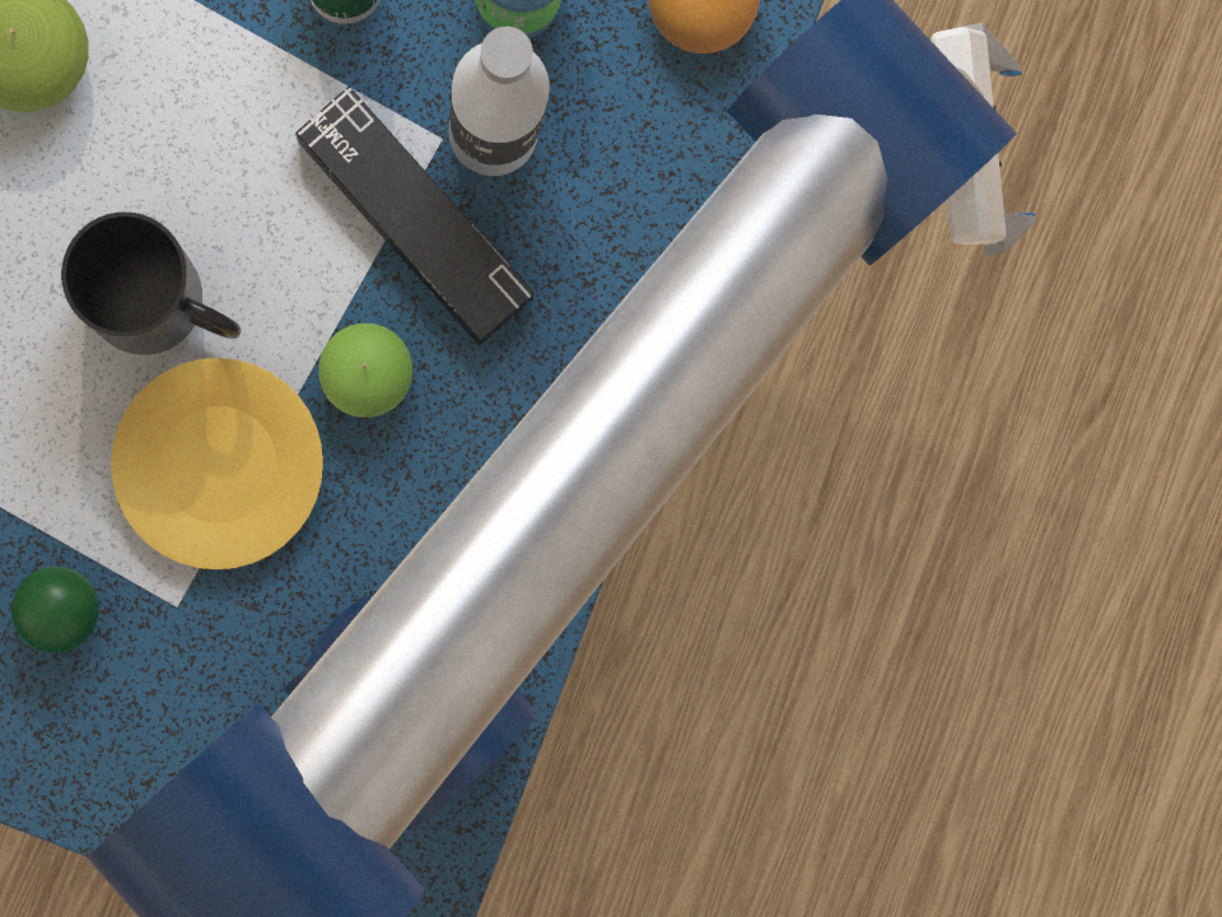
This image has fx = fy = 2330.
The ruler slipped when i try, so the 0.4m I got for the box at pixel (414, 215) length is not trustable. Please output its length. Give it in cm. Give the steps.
Depth ≈ 153.3 cm
Opposite edges: (321, 111), (507, 320)
Span in pixels = sqrt((507 - 321)^2 + (320 - 111)^2) = 280 px
Real span = depth * span in pixels / focal length = 153.3 * 280 / 2330 = 18.4 cm
